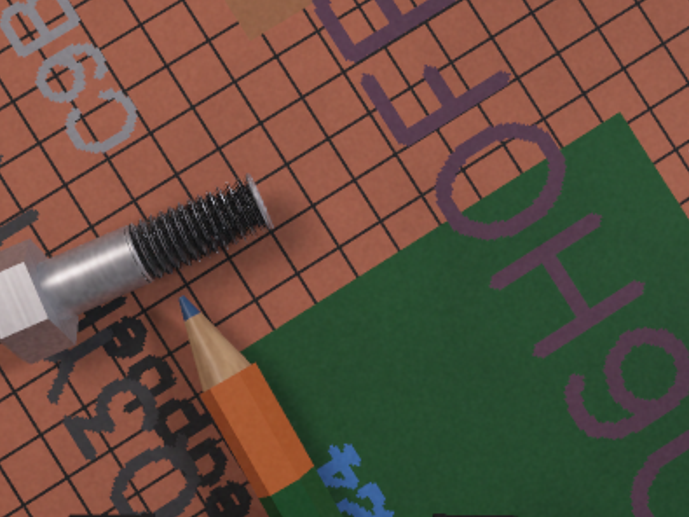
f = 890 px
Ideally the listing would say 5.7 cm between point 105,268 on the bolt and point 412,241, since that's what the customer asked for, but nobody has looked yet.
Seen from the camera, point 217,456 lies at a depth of 14.5 cm.
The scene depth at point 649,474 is 14.5 cm.
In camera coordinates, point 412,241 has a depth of 14.7 cm.
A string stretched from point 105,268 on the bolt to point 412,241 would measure 4.9 cm.
